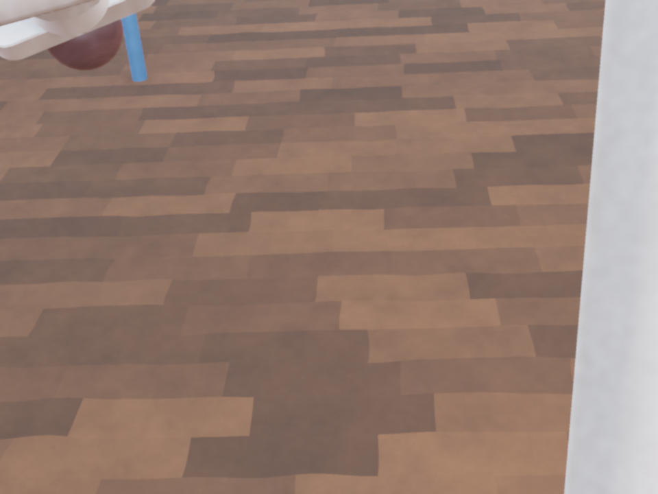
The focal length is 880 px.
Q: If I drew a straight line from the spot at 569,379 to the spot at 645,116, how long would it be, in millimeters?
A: 613
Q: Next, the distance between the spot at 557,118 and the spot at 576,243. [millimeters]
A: 374
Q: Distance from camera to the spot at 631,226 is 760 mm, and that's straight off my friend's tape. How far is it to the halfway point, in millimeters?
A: 380
